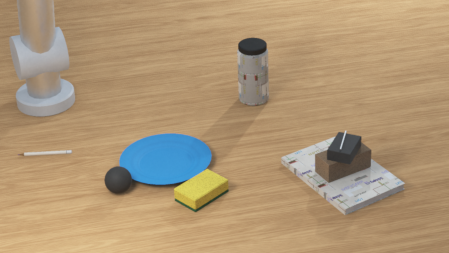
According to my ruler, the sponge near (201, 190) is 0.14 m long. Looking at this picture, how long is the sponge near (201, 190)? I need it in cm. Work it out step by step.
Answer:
True size ≈ 14.0 cm (as stated)
So the length is 14.0 cm.
